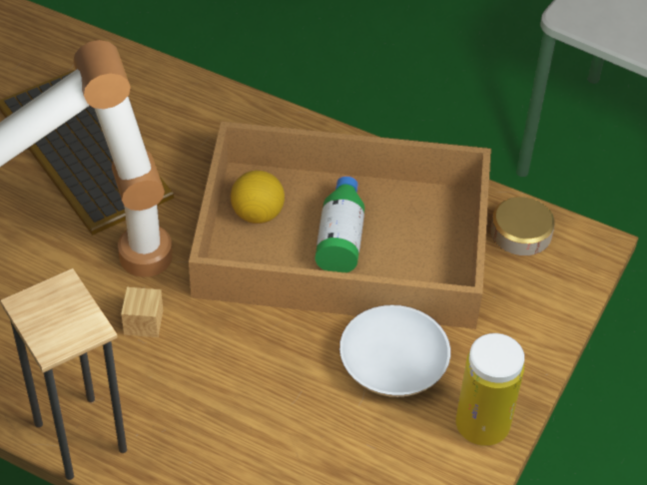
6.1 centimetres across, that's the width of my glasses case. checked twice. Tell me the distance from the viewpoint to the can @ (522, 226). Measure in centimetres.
193

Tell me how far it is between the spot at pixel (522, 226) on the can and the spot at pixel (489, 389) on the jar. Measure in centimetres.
36

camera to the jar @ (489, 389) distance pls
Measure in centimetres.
164

